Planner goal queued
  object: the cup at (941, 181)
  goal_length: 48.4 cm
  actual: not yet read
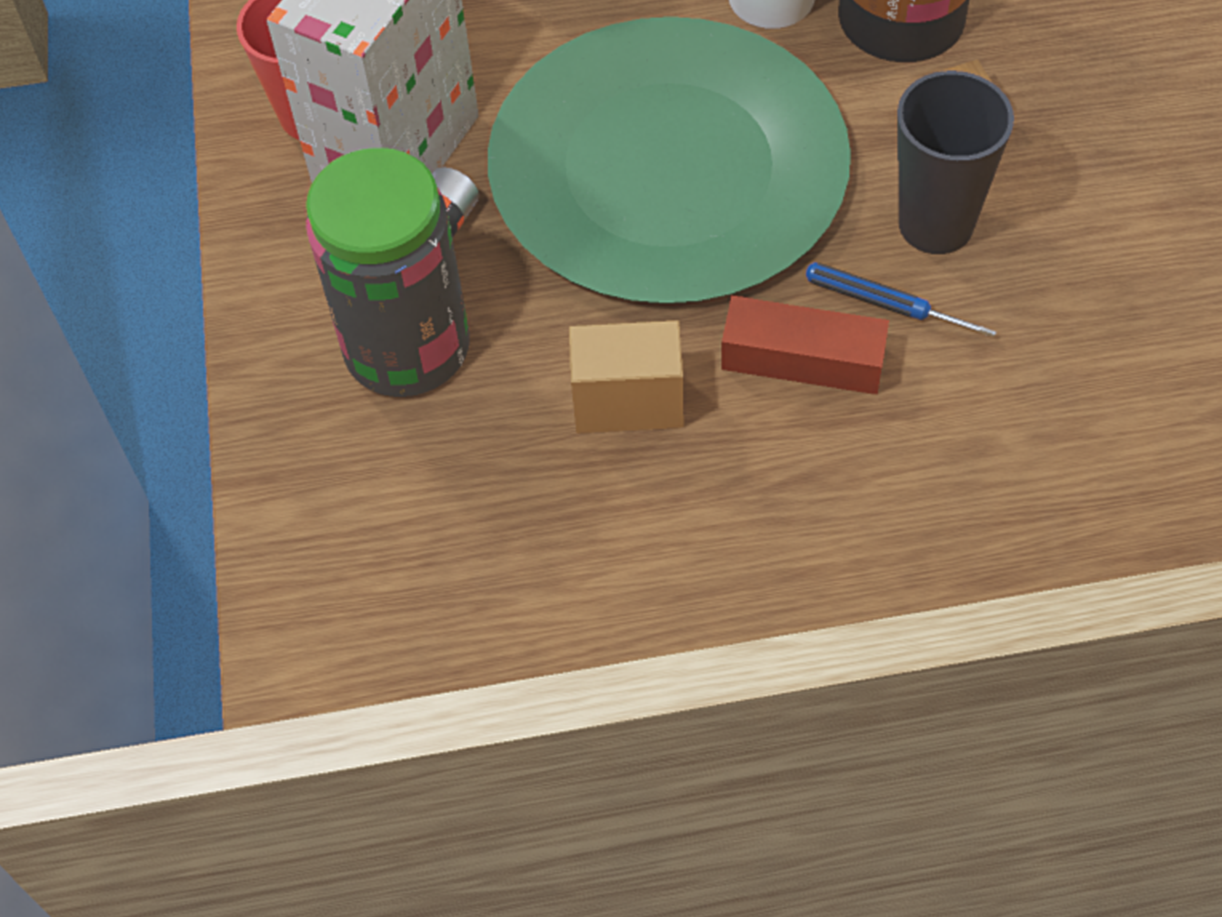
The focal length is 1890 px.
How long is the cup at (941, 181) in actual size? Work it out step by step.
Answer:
Depth ≈ 115.3 cm
Edges: (955, 71), (955, 250)
Span in pixels = 250 - 71 = 179 px
True span = depth · span in pixels / focal length = 115.3 · 179 / 1890 = 10.9 cm
